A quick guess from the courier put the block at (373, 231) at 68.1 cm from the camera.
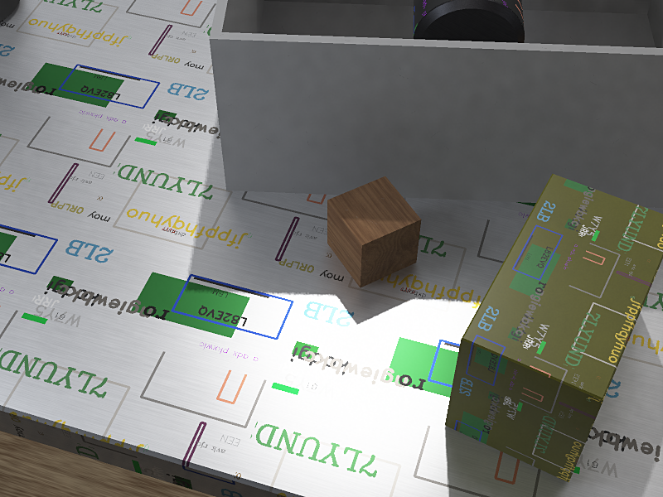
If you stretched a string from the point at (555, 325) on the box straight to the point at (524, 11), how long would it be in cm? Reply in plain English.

~35.5 cm

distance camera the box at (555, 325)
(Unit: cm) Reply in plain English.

Its depth is about 45.9 cm.

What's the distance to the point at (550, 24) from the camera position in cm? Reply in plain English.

I'd say 72.9 cm.

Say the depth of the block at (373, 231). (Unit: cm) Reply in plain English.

I'd say 55.1 cm.

